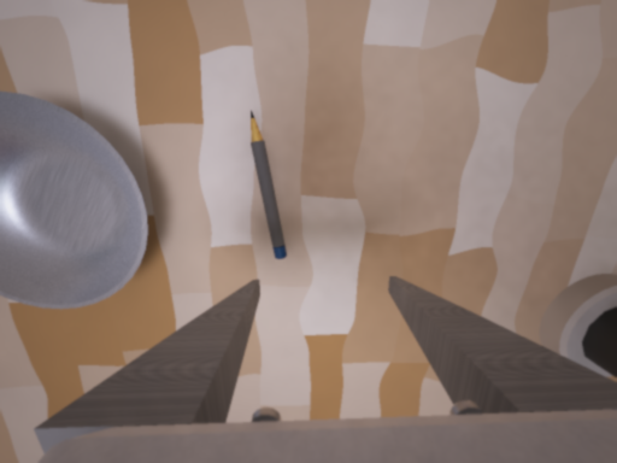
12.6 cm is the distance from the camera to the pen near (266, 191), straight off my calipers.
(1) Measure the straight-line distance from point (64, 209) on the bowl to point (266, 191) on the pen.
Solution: Roughly 10.8 cm
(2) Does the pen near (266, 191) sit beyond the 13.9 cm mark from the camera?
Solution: No
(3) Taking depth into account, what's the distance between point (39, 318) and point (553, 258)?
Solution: Roughly 32.1 cm
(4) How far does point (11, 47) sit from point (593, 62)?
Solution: Roughly 28.4 cm
